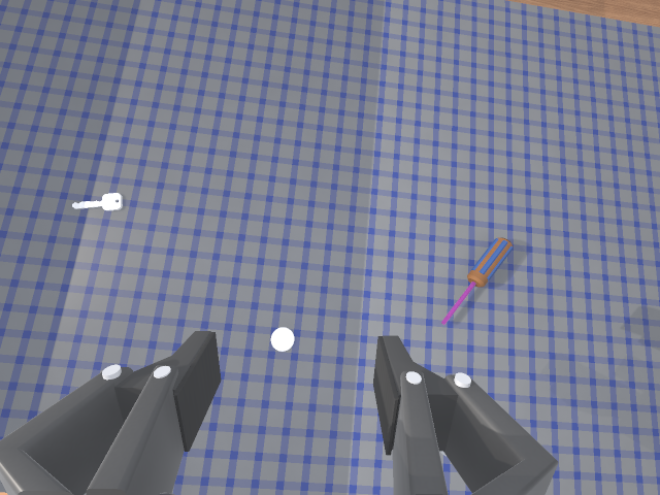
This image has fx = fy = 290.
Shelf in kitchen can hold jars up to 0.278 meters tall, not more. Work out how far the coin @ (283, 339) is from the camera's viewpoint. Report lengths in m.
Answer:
Looks like 0.321 meters.
